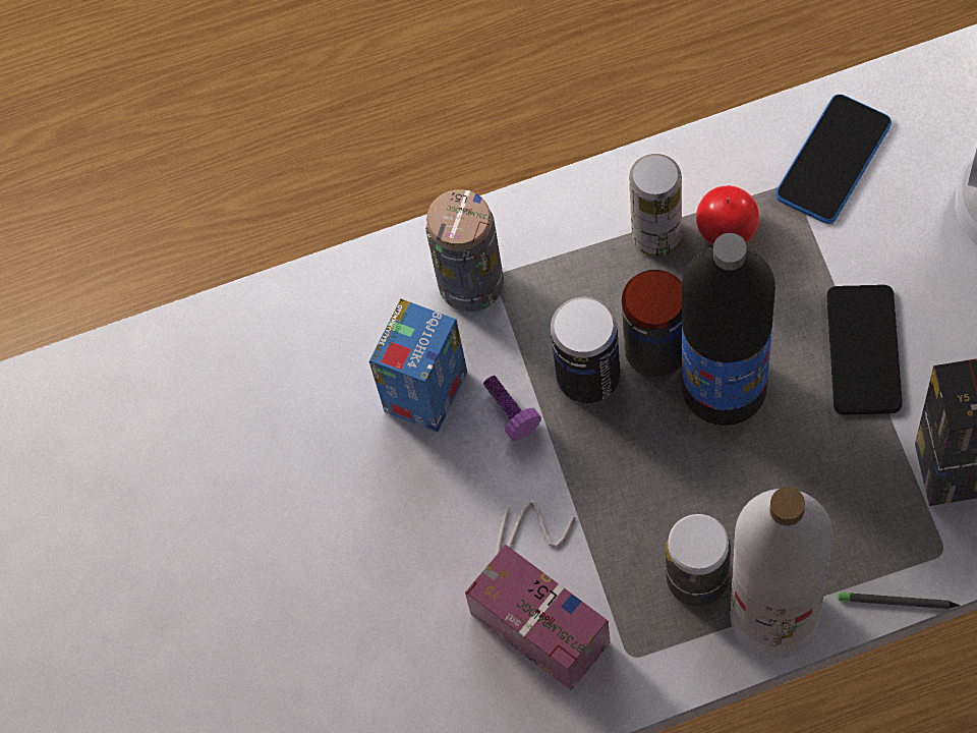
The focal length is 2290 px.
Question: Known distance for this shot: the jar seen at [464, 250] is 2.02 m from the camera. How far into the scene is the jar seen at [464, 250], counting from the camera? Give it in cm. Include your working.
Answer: Distance from the camera ≈ 202.0 cm, as given
So the depth is 202.0 cm.
